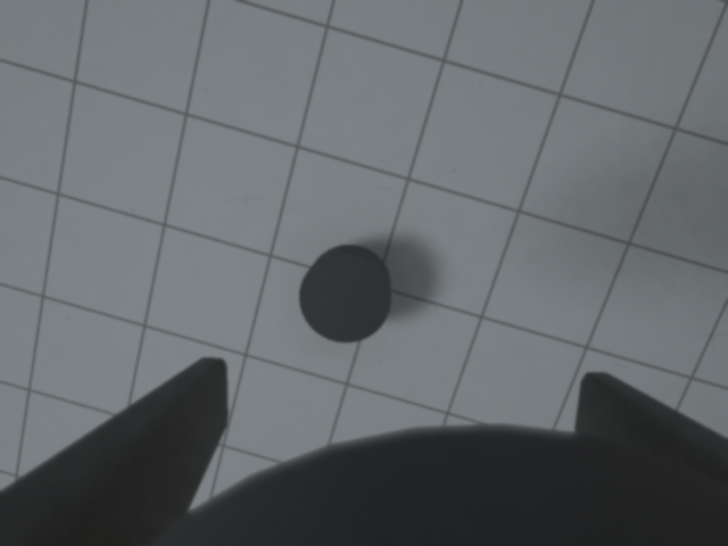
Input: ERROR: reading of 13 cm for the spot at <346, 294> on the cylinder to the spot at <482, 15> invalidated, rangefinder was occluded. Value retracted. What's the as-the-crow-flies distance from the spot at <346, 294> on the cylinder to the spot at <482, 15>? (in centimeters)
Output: 11.8
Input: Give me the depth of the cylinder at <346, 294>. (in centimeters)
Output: 19.8
